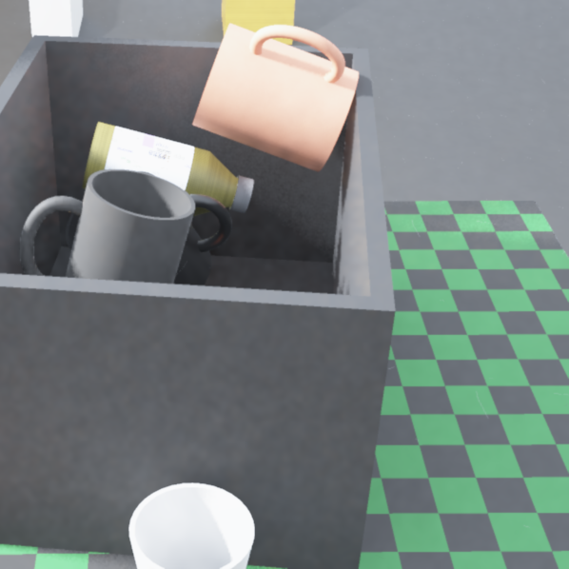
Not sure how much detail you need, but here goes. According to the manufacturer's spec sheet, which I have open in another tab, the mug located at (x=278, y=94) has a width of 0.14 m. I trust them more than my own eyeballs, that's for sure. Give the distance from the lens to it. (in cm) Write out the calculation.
True size: about 14.0 cm, as given
Edges: (214, 64), (346, 113)
Size in pixels = sqrt((346 - 214)^2 + (113 - 64)^2) = 141 px
Focal length: about 1020 px
Depth = focal length * true size / size in pixels = 1020 * 14.0 / 141 = 101.3 cm
